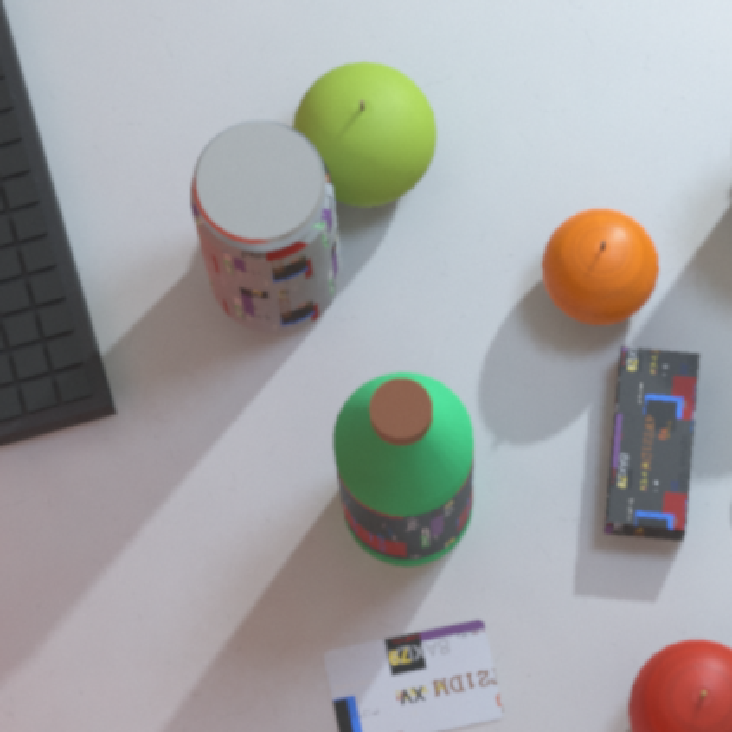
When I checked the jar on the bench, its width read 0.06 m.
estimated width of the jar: 0.06 m.
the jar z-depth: 1.29 m.
